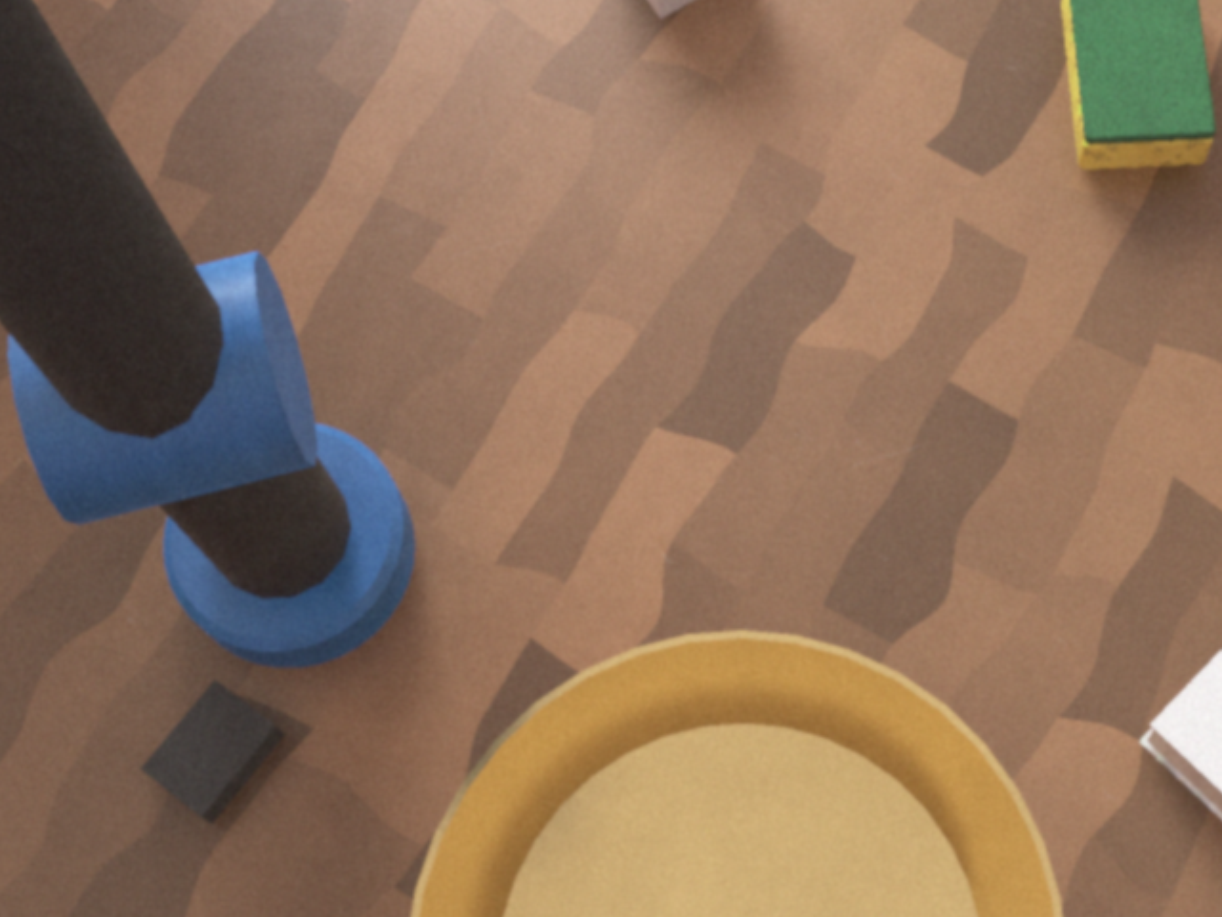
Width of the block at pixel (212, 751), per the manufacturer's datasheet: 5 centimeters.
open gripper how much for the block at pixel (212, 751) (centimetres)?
5 centimeters
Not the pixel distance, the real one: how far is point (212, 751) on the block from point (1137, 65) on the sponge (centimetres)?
~56 centimeters
